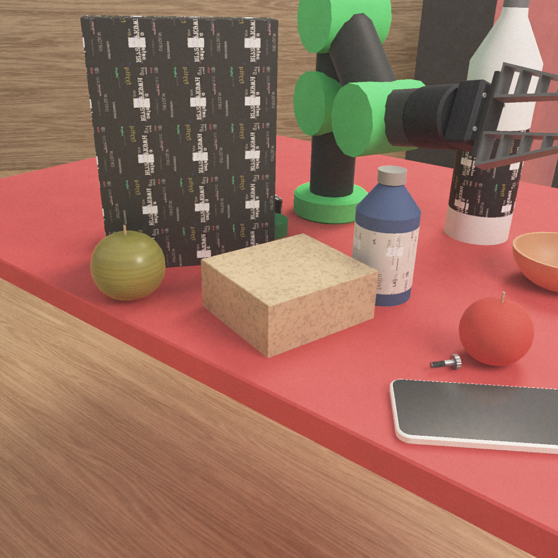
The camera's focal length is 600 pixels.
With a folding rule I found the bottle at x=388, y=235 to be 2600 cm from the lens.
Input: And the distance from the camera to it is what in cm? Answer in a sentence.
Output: It looks closer to 61.3 cm, so I'd double-check that 2600 cm.
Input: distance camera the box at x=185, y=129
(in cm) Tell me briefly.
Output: Depth: 66.1 cm.
